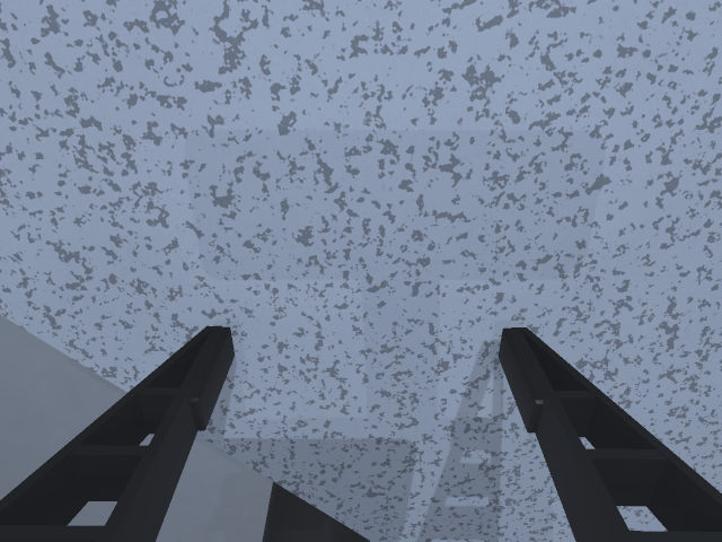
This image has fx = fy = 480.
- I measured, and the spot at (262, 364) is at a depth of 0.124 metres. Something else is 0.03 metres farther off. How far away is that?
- 0.154 metres
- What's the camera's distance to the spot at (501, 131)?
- Approximately 0.099 metres
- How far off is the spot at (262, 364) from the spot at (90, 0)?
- Approximately 0.086 metres
